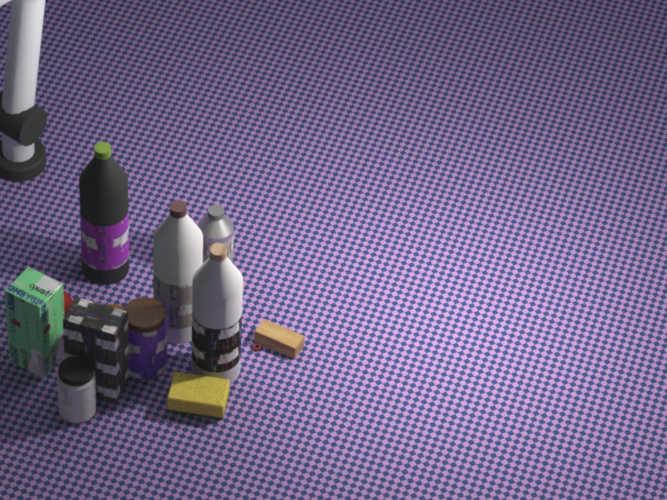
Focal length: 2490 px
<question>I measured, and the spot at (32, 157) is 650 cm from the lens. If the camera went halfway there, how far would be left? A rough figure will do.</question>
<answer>325 cm</answer>
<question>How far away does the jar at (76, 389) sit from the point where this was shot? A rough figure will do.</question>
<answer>585 cm</answer>
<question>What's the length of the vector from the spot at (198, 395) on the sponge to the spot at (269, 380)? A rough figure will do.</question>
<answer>21 cm</answer>
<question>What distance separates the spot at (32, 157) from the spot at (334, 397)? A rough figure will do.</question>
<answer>109 cm</answer>
